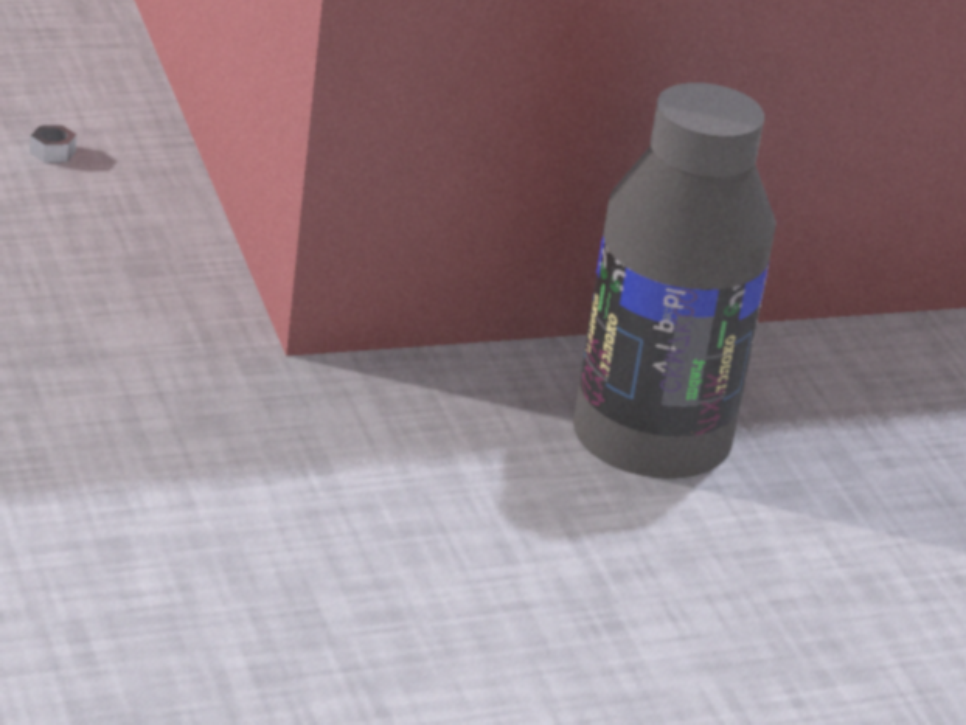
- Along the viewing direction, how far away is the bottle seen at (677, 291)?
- 31.9 in
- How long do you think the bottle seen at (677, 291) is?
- 4.5 in
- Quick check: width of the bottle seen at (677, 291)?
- 1.8 in
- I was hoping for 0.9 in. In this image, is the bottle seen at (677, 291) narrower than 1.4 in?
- no
